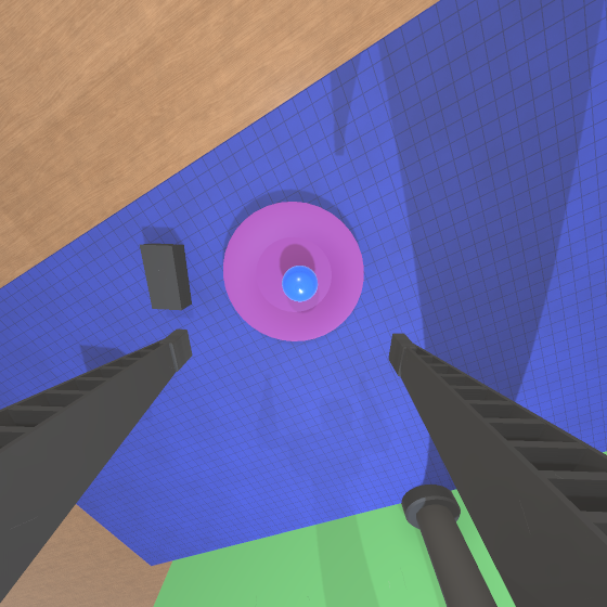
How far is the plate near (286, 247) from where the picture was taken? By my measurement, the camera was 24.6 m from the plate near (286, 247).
That 24.6 m doesn't fit this picture. I'd estimate 24.6 centimeters.
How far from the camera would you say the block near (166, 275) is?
I'd estimate 24.3 centimeters.
